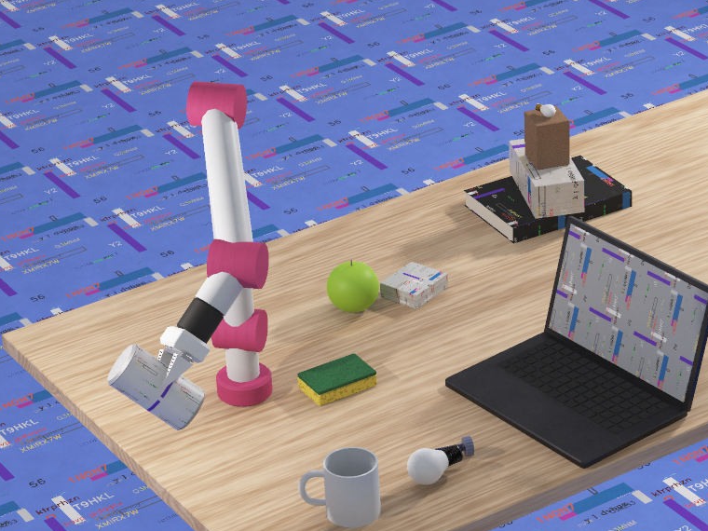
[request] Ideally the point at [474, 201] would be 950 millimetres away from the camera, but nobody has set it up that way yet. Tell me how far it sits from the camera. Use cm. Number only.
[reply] 436
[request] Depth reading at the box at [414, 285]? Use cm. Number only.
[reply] 411
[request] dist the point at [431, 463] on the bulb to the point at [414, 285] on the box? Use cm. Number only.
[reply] 54
